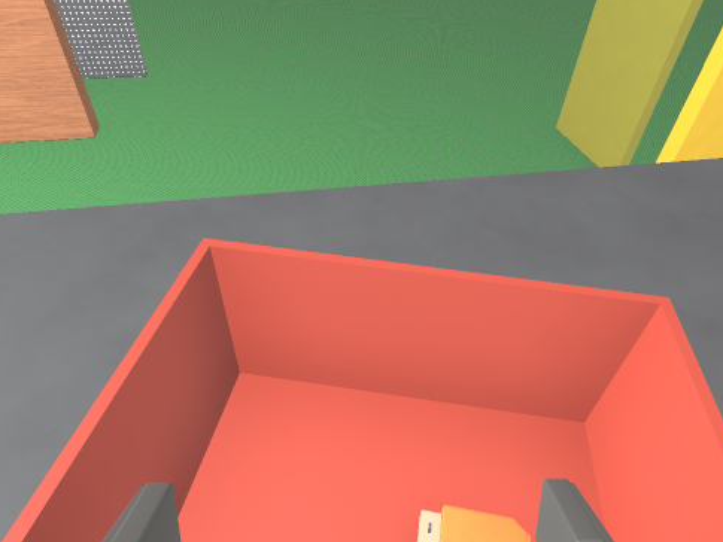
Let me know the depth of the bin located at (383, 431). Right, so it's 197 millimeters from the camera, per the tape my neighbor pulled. 197 millimeters
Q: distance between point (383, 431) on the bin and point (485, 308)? around 69 millimeters
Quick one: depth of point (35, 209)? around 1633 millimeters
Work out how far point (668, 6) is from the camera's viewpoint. around 1553 millimeters
